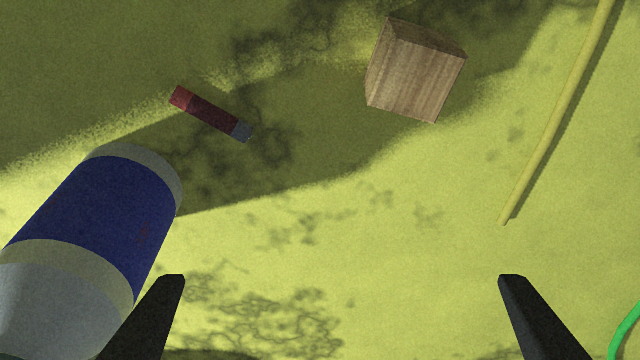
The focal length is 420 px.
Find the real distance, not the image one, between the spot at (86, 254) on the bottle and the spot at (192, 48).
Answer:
108 mm.
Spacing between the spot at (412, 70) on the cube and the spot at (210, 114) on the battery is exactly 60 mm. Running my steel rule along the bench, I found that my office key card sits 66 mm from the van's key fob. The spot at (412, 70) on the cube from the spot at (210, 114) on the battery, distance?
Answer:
60 mm.
